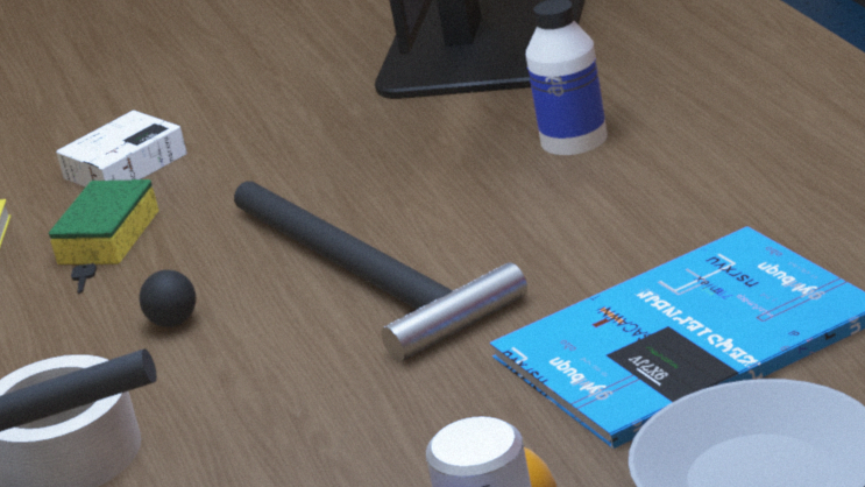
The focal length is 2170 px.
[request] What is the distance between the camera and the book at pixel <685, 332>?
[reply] 146 cm
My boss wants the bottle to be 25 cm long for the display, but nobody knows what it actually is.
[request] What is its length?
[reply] 13 cm
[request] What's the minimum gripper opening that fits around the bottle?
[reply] 5 cm
